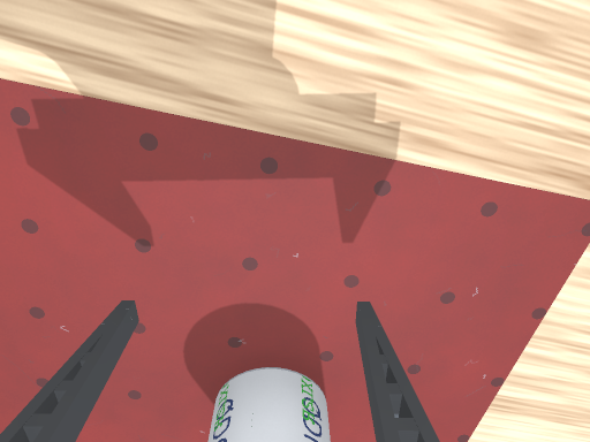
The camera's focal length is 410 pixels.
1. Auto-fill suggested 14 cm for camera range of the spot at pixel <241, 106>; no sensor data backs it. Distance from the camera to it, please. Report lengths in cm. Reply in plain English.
The camera sees the spot at pixel <241, 106> at a depth of 13.6 cm.
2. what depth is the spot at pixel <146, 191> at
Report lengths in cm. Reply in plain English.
The range from the camera to the spot at pixel <146, 191> is 14.9 cm.
